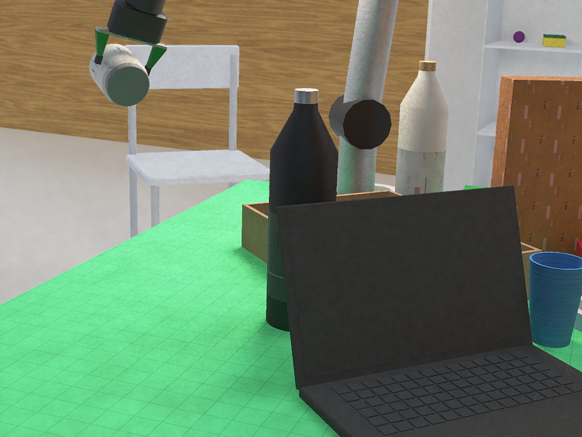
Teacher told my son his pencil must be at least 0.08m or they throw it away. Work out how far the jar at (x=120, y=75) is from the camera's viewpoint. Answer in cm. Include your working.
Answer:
Actual size ~ 8.1 cm
Edge pixels: (101, 89), (138, 61)
Apparent size = sqrt((138 - 101)**2 + (89 - 61)**2) = 46 px
Focal length ~ 870 px
Depth = focal length * actual size / apparent size = 870 * 8.1 / 46 = 153.2 cm
